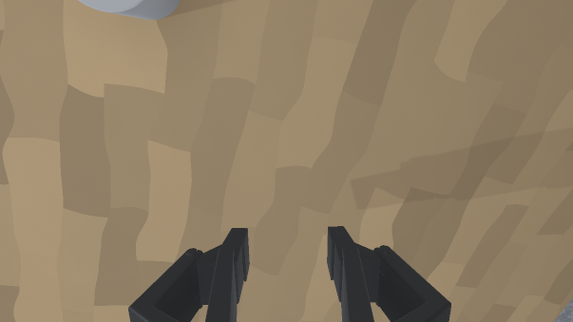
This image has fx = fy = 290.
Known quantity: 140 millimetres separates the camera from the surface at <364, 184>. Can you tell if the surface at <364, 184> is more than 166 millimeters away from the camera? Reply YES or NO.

NO

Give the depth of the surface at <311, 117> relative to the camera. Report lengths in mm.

123

